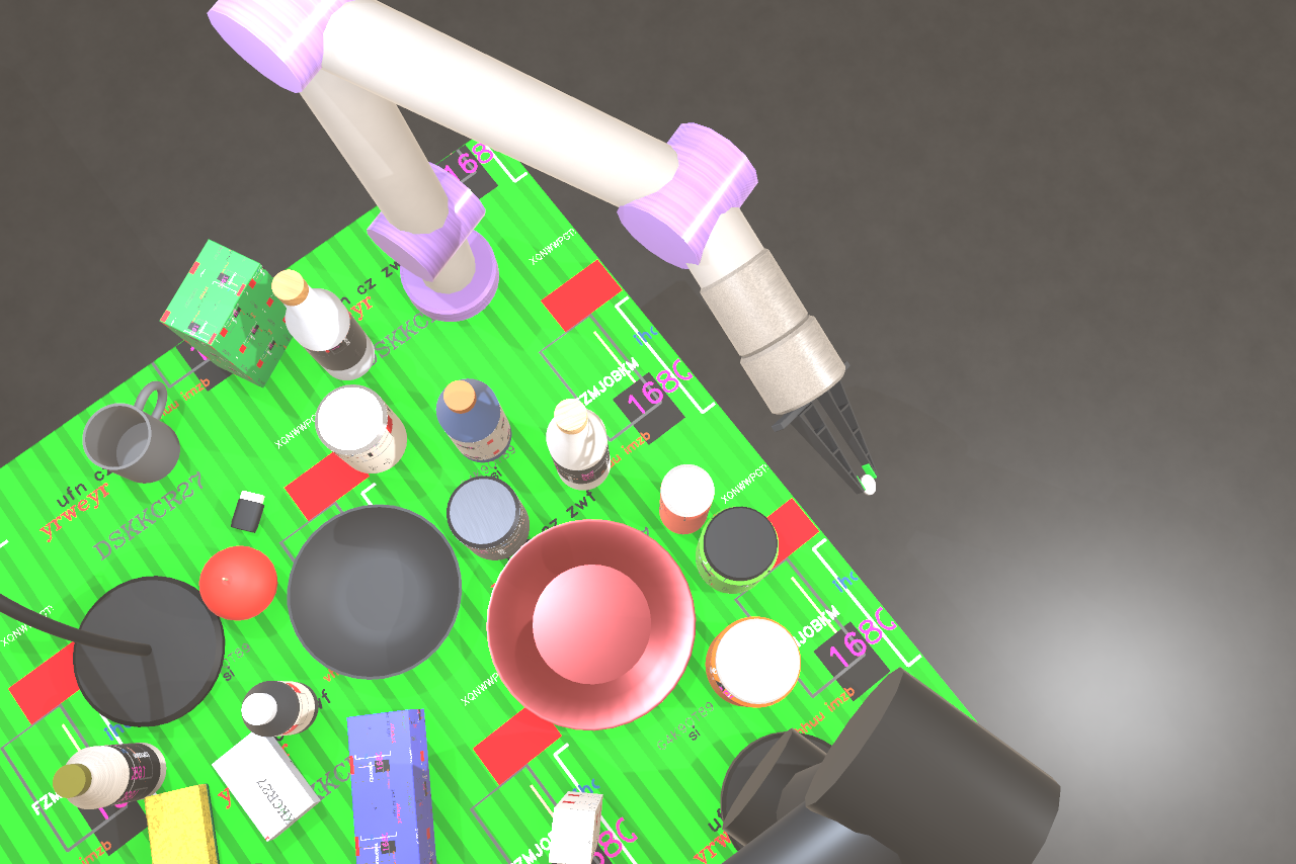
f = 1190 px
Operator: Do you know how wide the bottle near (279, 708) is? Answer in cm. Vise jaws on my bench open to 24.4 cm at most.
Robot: 5.3 cm
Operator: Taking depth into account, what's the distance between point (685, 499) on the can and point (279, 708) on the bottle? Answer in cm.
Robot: 44.4 cm
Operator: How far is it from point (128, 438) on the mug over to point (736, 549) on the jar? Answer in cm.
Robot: 68.5 cm
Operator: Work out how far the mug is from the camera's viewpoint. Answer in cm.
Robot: 130.8 cm
